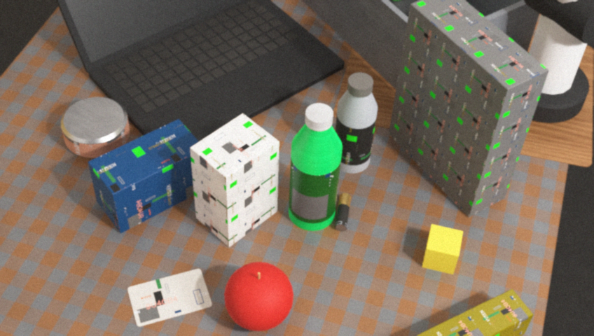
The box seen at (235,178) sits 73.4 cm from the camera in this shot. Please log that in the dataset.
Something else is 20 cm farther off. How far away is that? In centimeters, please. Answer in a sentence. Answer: Going by the figure you gave, it's 93.4 cm.
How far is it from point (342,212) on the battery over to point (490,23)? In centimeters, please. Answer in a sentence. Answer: The vector from point (342,212) on the battery to point (490,23) has a length of 22.2 cm.
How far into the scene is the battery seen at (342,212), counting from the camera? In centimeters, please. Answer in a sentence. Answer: The battery seen at (342,212) is at a depth of 81.5 cm.
